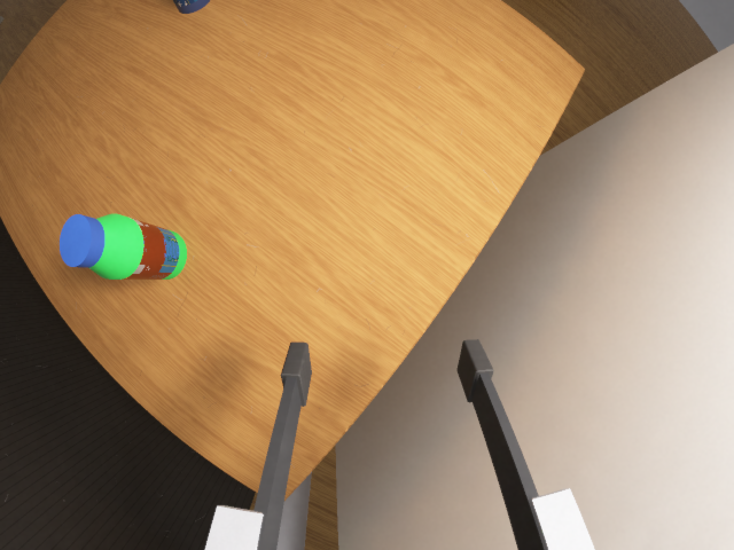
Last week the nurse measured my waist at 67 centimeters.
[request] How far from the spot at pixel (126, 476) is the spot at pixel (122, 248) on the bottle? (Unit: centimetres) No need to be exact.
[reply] About 32 centimeters.
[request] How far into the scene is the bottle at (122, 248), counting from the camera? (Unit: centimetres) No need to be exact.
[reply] About 15 centimeters.
